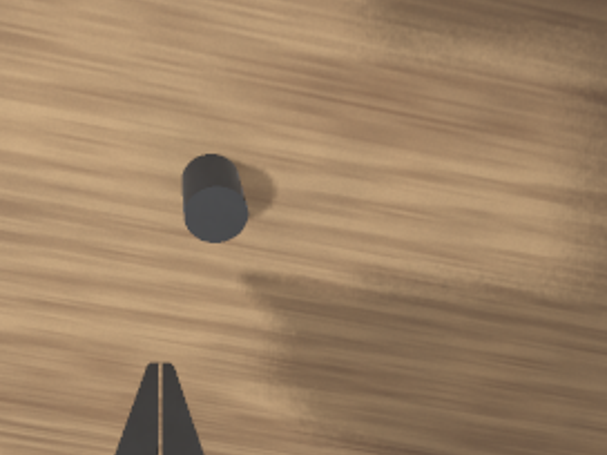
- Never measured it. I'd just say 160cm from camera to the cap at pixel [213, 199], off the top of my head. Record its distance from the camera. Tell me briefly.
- Approximately 14.6cm.
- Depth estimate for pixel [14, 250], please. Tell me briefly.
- Maybe 16.4cm.
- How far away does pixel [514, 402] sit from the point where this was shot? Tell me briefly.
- Roughly 22.9cm.
